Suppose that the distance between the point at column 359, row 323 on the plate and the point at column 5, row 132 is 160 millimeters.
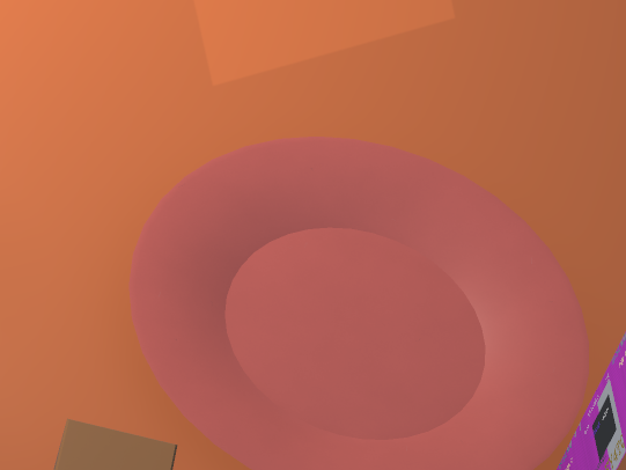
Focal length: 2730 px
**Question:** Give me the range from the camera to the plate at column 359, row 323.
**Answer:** 1049 millimeters.

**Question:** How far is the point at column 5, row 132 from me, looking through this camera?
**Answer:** 1076 millimeters.

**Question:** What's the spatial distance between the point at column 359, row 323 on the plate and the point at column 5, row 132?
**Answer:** 160 millimeters.

